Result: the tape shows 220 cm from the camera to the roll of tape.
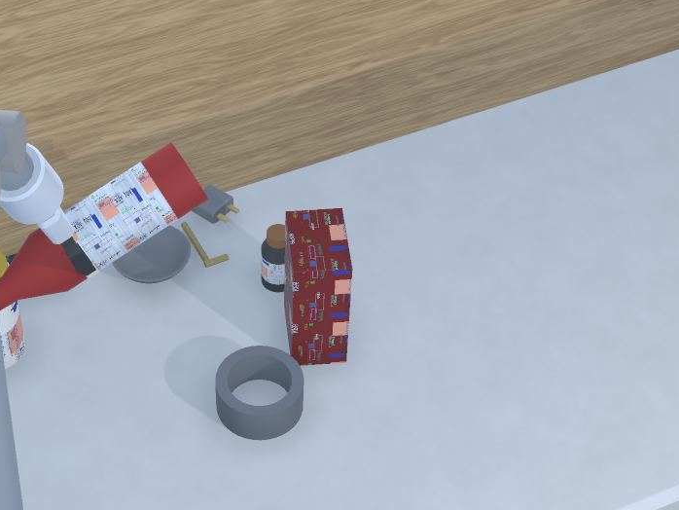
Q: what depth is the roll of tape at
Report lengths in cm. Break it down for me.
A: Depth = 220.0 cm (given)
No estimate is needed, so the answer is 220.0 cm.
